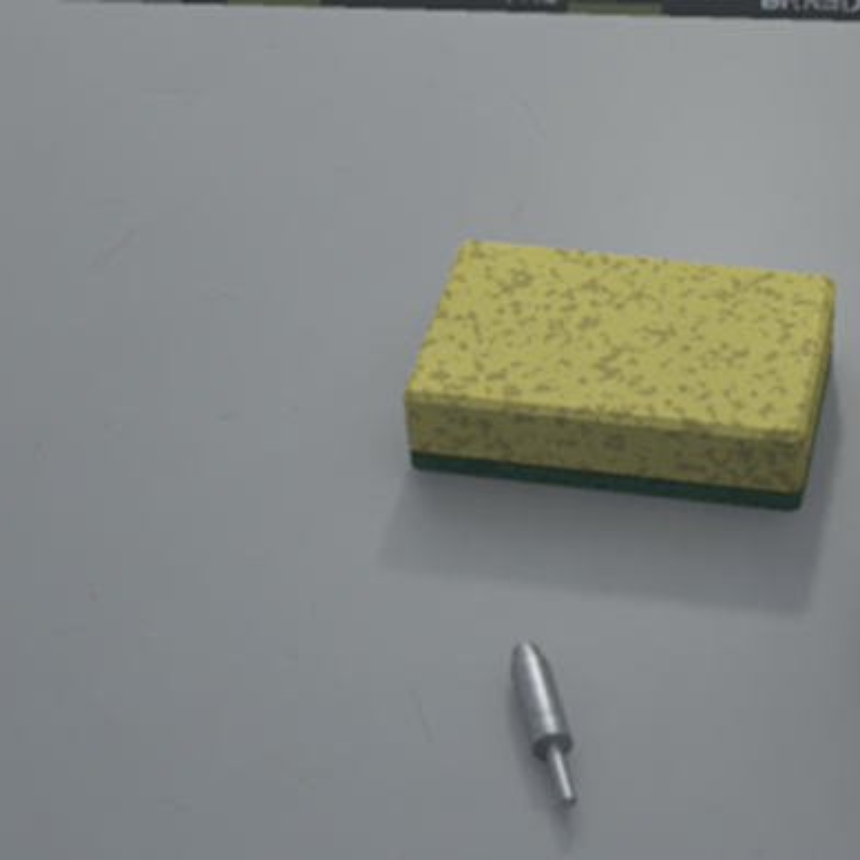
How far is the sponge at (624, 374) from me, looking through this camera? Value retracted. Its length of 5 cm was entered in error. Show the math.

True span: about 10.6 cm
Endpoints: (418, 350), (823, 395)
Span in pixels = sqrt((823 - 418)^2 + (395 - 350)^2) = 407 px
Focal length: about 2520 px
Depth = focal length * true span / span in pixels = 2520 * 10.6 / 407 = 65.6 cm
